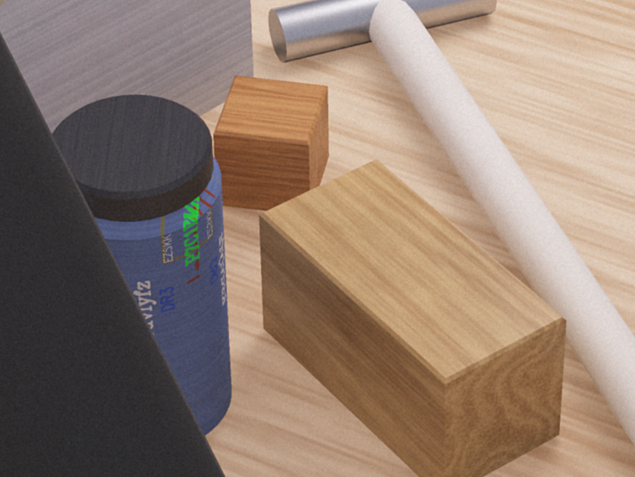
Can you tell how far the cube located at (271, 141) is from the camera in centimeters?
118.6

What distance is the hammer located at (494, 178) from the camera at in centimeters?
119.3

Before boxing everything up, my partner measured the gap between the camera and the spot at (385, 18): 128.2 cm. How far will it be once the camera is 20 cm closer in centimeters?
108.2

